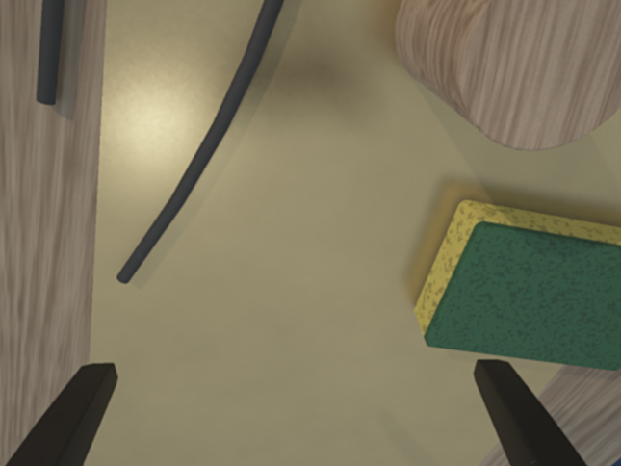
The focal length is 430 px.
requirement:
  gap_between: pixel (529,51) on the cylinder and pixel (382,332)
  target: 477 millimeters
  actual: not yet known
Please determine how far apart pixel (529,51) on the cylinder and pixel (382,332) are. ~168 millimeters.
